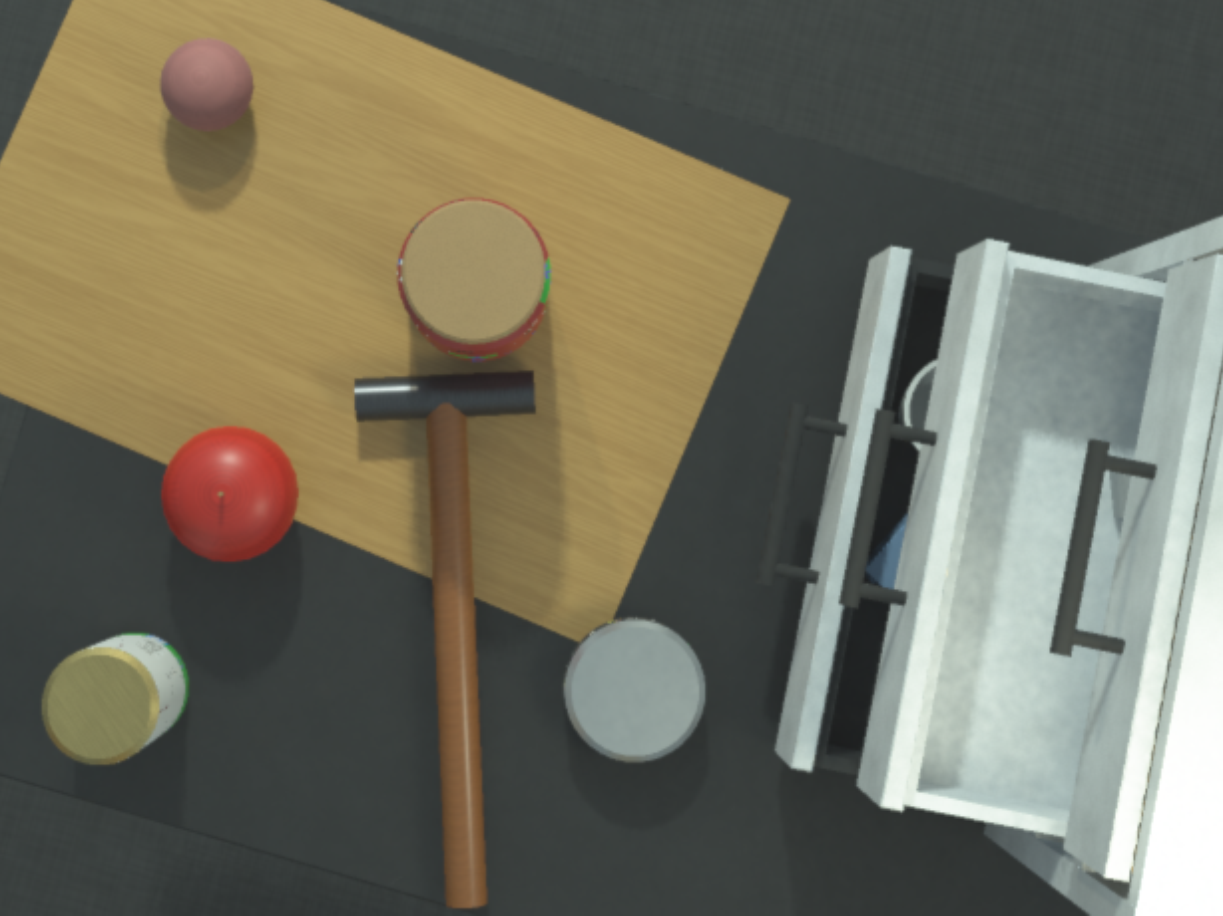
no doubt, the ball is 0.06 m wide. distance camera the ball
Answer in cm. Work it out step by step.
Physical size ≈ 6.0 cm, as given
Edge pixels: (174, 52), (239, 117)
Size in pixels = √((239 - 174)² + (117 - 52)²) = 92 px
Focal length ≈ 2250 px
Distance from the camera = focal length · physical size / size in pixels = 2250 · 6.0 / 92 = 146.7 cm
